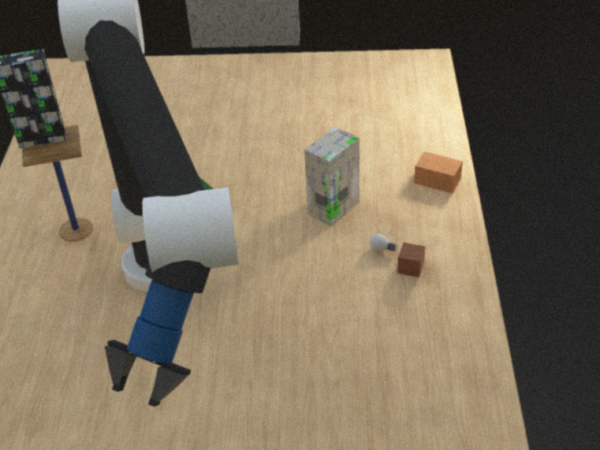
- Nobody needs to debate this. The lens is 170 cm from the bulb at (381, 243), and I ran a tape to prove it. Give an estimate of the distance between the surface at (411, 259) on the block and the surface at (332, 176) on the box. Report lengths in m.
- It comes to 0.221m.
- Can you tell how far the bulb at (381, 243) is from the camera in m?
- Depth: 1.7m.
